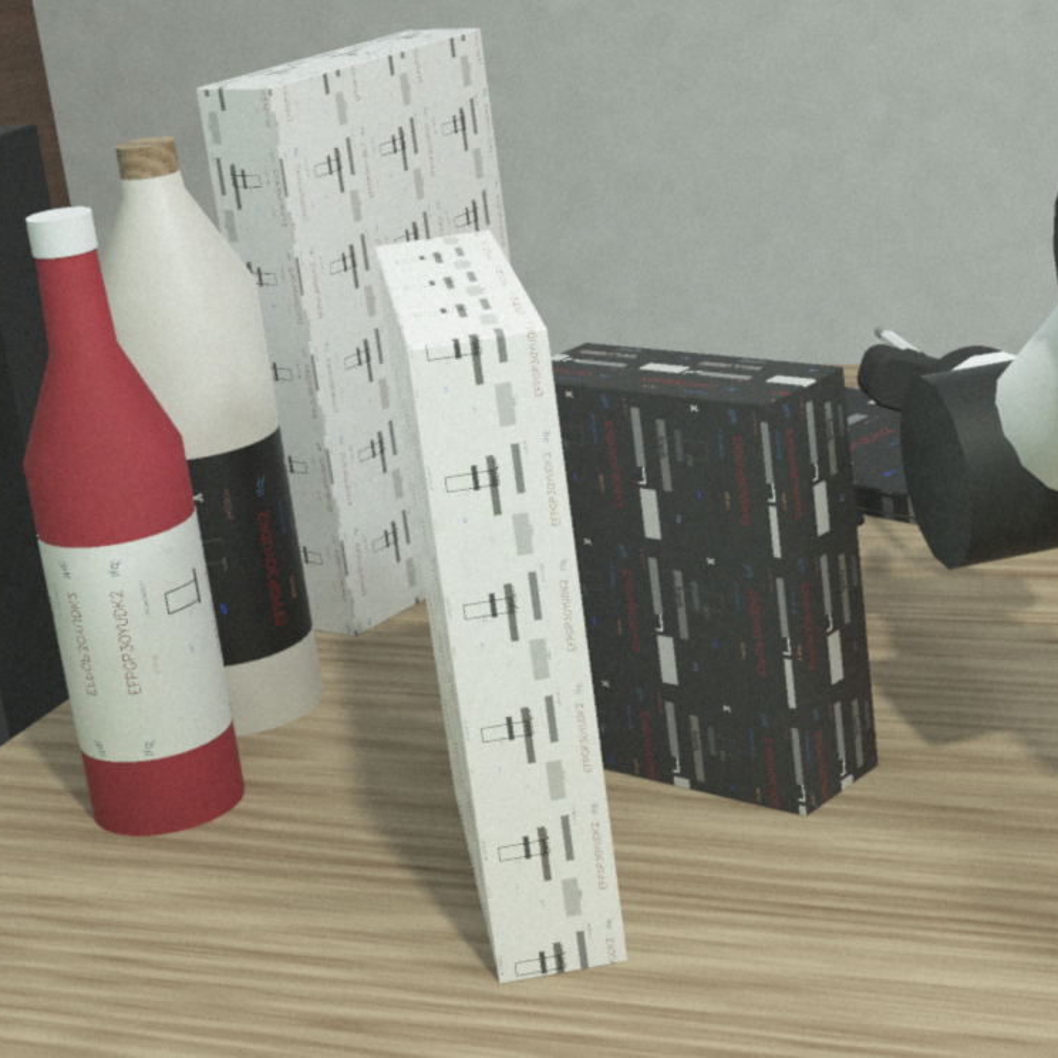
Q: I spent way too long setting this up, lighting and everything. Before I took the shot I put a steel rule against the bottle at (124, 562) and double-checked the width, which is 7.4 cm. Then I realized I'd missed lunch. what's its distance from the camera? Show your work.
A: Actual size = 7.4 cm (given)
Endpoints: (37, 536), (193, 505)
Apparent size = √((193 − 37)² + (536 − 505)²) = 159 px
Focal length ≈ 2460 px
Distance = focal length × actual size ÷ apparent size = 2460 × 7.4 ÷ 159 = 114.5 cm
